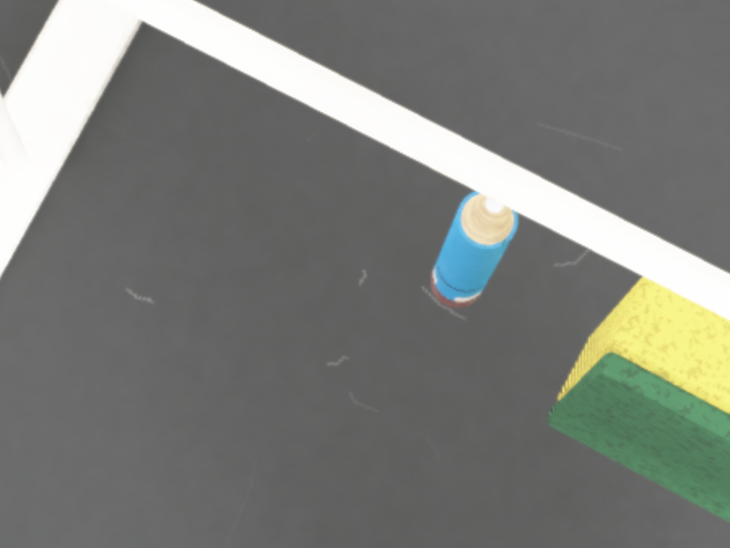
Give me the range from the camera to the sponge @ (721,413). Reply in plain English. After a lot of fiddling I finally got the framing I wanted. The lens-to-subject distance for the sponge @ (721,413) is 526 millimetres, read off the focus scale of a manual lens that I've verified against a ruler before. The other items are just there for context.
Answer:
That's given as 526 millimetres.
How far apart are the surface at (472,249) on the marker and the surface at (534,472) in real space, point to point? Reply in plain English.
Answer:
272 millimetres
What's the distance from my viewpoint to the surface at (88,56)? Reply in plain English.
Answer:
829 millimetres from the camera.
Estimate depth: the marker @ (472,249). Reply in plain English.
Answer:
It's 562 millimetres away.
